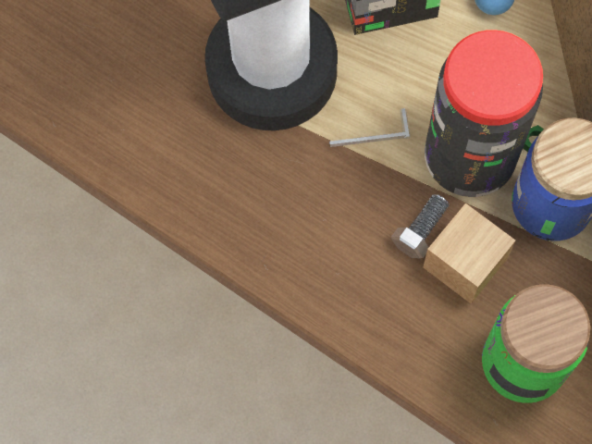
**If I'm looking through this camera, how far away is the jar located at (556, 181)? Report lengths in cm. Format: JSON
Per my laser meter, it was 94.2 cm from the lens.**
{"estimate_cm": 94.2}

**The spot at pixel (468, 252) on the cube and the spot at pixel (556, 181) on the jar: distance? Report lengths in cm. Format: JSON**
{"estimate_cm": 8.7}

